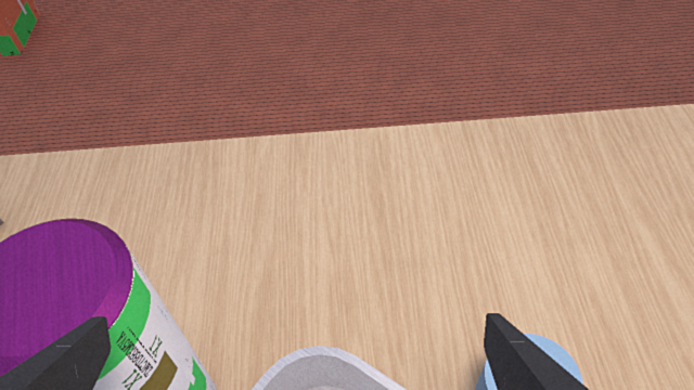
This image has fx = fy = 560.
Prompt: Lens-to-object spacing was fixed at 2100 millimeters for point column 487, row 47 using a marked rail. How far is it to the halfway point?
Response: 1050 millimeters

